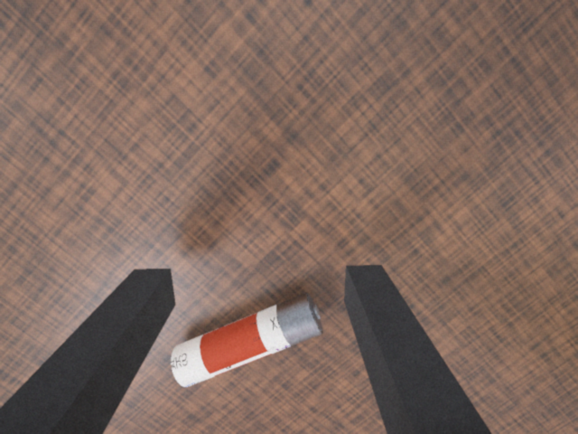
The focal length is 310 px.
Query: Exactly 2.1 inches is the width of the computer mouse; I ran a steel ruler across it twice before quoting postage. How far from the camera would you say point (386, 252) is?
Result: Estimated at 5.5 inches.
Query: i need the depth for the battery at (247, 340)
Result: Somewhere near 5.1 inches.
